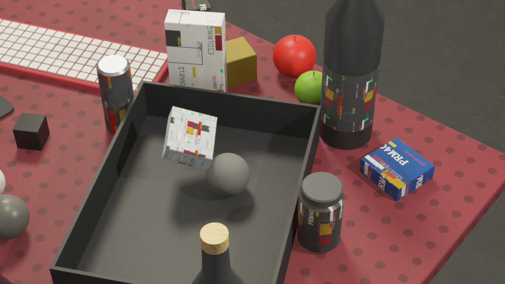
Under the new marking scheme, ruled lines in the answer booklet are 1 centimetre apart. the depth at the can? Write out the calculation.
True size ≈ 5.1 cm
Opposite edges: (101, 96), (133, 91)
Apparent size = √((133 − 101)² + (96 − 91)²) = 32 px
Focal length ≈ 890 px
Depth = focal length × true size ÷ apparent size = 890 × 5.1 ÷ 32 = 141.8 cm
